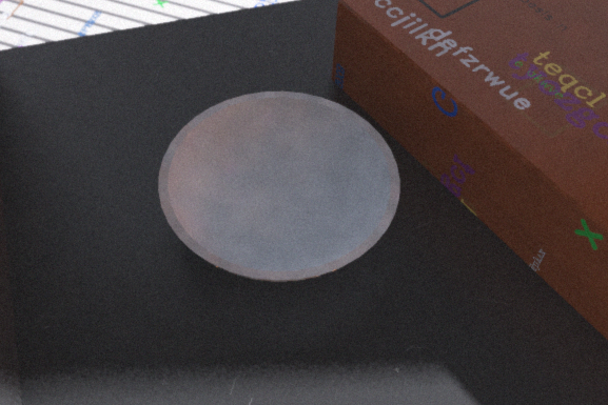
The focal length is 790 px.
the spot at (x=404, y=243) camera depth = 26.3 cm
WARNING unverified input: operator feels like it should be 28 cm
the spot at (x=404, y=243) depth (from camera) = 26.3 cm
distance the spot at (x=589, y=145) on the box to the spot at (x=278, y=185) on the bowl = 10 cm
